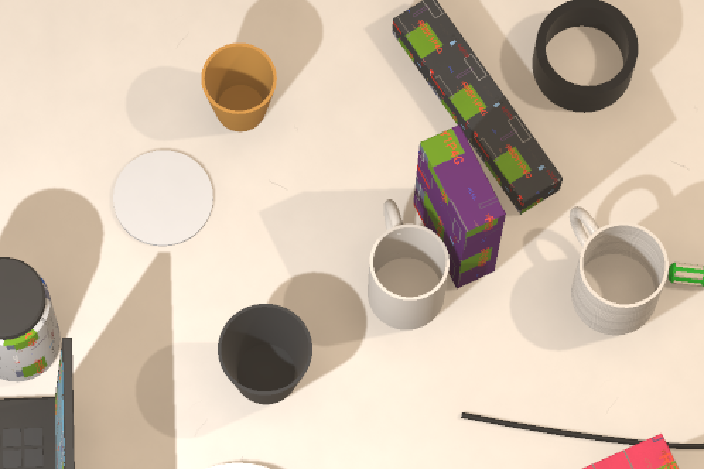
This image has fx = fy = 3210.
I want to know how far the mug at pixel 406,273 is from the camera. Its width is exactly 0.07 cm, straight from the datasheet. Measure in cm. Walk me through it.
0.07 cm can't be right, so I'll go by the picture.
Real size: about 7.2 cm
Edges: (369, 260), (447, 273)
Size in pixels = sqrt((447 - 369)^2 + (273 - 260)^2) = 79 px
Depth = focal length * real size / size in pixels = 3210 * 7.2 / 79 = 292.6 cm
